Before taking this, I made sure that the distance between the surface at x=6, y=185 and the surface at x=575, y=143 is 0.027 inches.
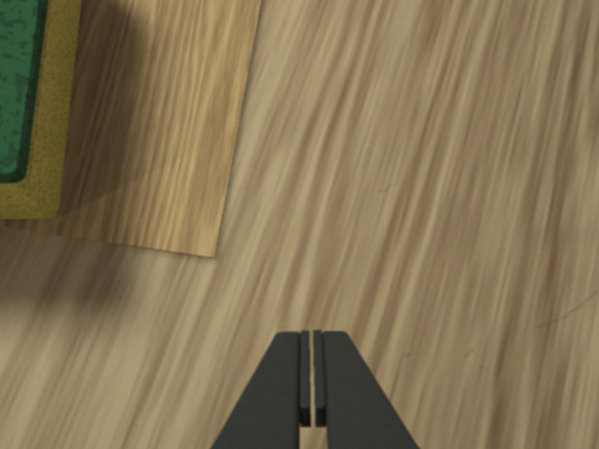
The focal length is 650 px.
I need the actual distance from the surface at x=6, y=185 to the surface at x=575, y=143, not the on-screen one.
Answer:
Roughly 7.6 inches. The 0.027 inches figure must have the wrong number or unit.
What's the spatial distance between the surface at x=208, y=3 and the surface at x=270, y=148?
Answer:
2.5 inches.
